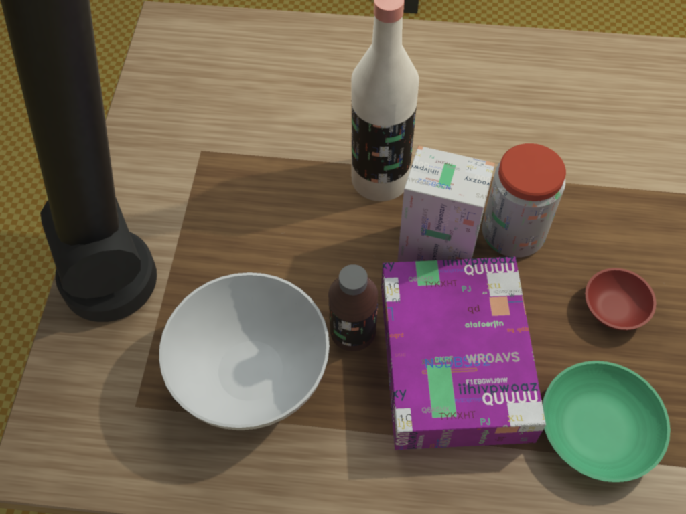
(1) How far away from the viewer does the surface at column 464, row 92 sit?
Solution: 1179 millimeters
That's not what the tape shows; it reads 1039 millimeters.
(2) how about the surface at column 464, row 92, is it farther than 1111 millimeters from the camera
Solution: No
